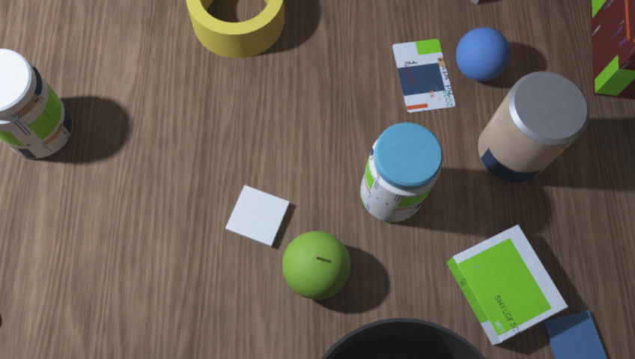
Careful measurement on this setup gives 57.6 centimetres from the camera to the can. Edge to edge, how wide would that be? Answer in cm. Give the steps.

Depth ~ 57.6 cm, as given
Edges: (504, 99), (559, 154)
Size in the image = sqrt((559 - 504)**2 + (154 - 99)**2) = 78 px
Focal length ~ 630 px
Real size = depth * size in the image / focal length = 57.6 * 78 / 630 = 7.1 cm
